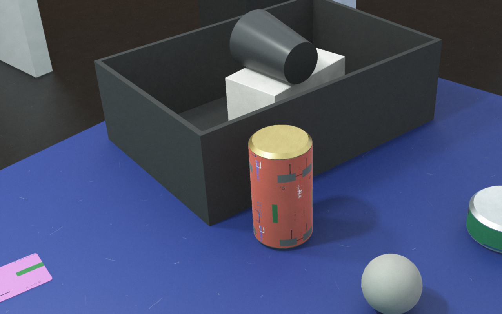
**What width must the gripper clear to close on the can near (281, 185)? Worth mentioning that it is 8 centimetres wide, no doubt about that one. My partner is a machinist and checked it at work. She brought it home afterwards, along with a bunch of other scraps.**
8 centimetres

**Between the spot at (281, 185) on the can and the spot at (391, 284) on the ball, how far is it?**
about 18.6 centimetres

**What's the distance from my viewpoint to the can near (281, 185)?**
about 85.8 centimetres

